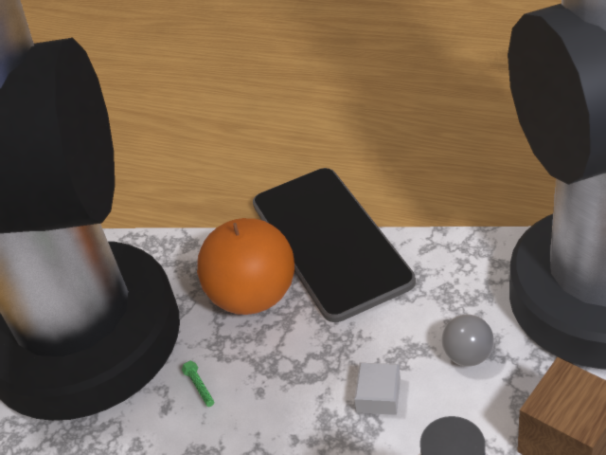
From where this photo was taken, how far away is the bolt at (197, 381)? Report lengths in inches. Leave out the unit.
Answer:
24.3
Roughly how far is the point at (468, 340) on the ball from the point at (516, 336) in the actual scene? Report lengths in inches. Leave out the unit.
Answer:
2.1
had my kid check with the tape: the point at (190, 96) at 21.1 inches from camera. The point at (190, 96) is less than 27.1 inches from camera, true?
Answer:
yep
